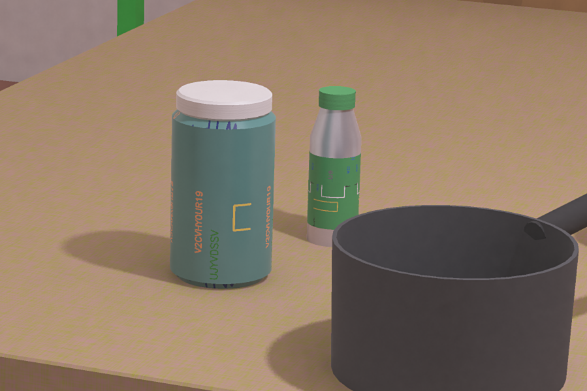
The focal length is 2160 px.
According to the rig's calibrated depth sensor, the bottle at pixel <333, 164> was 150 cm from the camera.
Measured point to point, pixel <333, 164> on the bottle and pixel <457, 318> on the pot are 31 cm apart.
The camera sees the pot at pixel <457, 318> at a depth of 121 cm.
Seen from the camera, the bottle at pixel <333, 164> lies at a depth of 150 cm.
